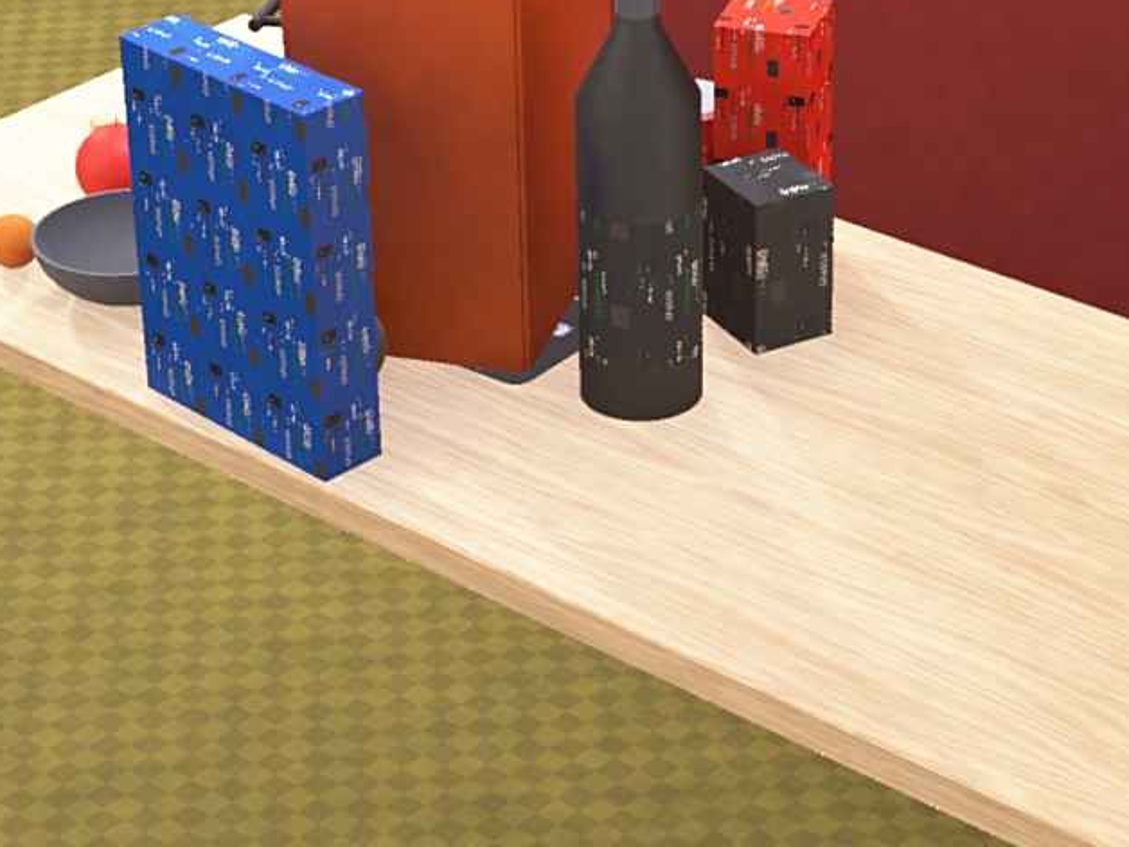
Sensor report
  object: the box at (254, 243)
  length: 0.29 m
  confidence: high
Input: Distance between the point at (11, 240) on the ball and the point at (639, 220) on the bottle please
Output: 0.55 m
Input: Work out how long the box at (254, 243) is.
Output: 0.29 m
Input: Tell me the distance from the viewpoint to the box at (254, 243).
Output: 2.3 m
